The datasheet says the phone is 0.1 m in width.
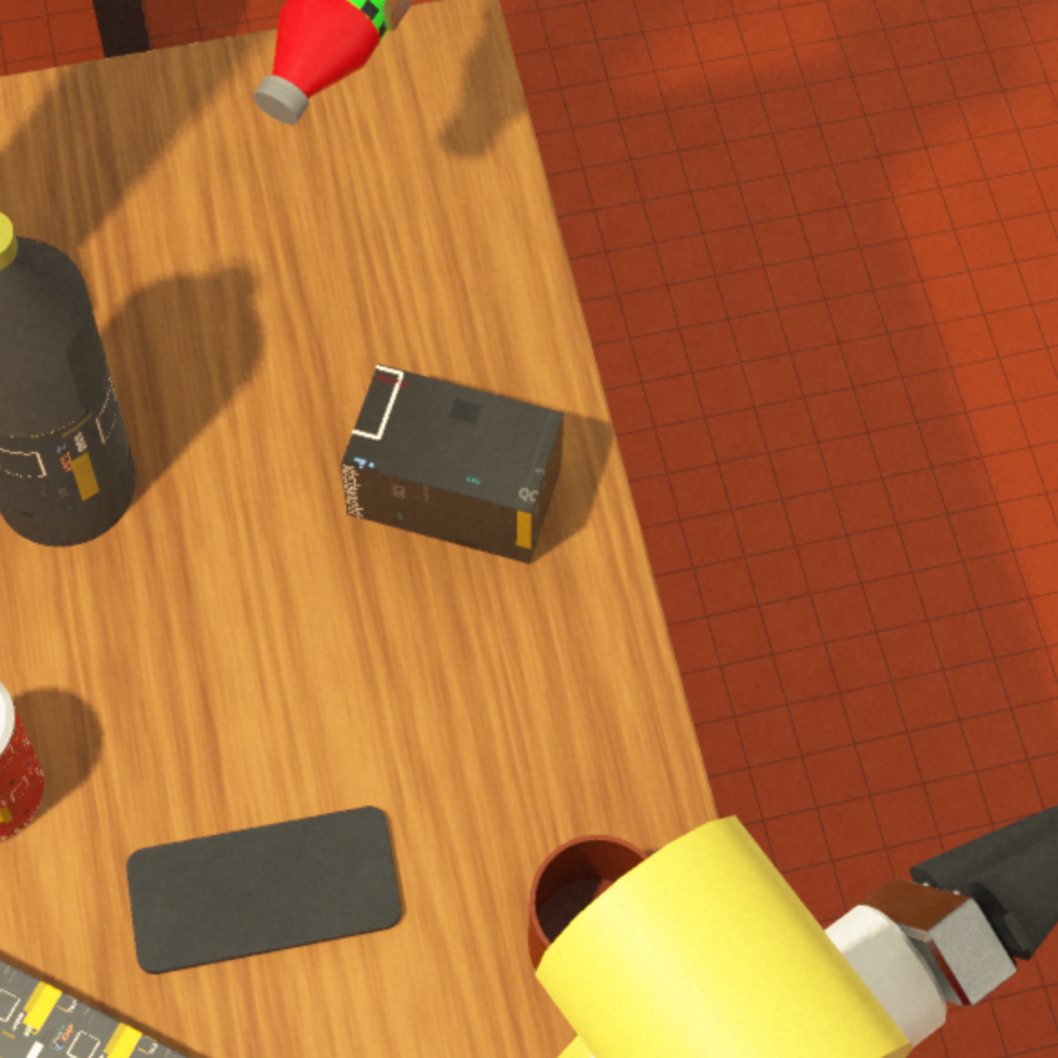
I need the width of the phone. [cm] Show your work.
Actual size ≈ 10.0 cm (your figure)
There's nothing to calculate: the width is 10.0 cm.
